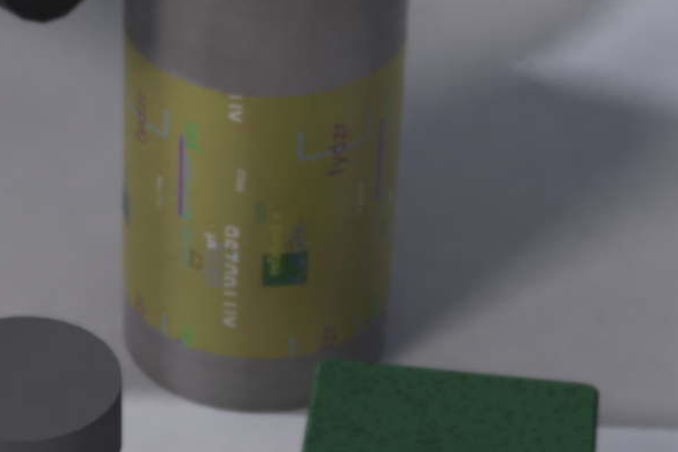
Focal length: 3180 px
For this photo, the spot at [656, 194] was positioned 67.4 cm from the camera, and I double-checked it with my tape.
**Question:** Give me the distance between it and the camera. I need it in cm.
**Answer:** 67.4 cm

